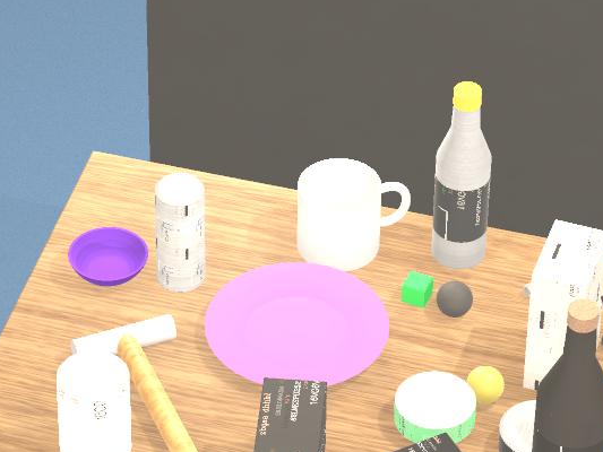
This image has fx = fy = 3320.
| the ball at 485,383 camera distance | 11.4 feet |
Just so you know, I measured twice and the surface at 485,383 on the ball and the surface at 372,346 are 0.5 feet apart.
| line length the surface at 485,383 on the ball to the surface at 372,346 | 0.5 feet |
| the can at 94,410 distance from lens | 11.9 feet |
